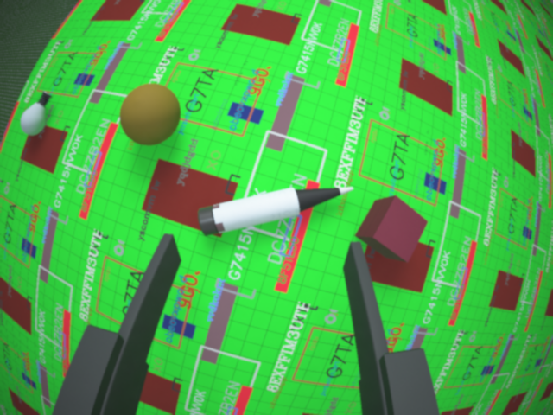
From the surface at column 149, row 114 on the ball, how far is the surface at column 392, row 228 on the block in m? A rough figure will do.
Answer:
approx. 0.15 meters
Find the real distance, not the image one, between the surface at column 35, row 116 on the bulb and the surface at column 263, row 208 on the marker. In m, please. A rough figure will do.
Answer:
approx. 0.2 meters
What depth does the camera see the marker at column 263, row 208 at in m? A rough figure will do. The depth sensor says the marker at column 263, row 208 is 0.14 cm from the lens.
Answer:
Roughly 0.14 meters. The 0.14 cm figure must have the wrong number or unit.
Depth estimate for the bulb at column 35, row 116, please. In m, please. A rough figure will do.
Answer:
approx. 0.13 meters
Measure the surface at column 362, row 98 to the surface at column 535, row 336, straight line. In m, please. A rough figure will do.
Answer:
approx. 0.36 meters
